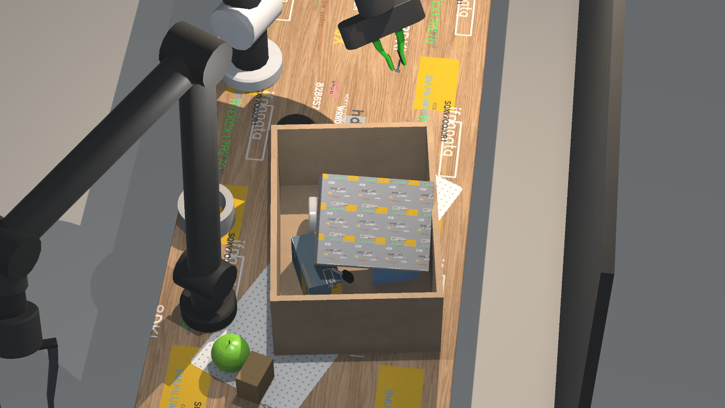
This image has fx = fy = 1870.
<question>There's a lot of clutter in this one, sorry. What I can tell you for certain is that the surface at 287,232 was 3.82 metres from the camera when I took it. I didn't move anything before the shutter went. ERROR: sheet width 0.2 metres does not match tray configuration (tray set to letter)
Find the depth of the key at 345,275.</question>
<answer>3.66 metres</answer>
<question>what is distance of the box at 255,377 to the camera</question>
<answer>3.53 metres</answer>
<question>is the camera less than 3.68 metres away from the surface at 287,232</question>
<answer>No</answer>
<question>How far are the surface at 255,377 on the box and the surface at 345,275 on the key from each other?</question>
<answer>0.29 metres</answer>
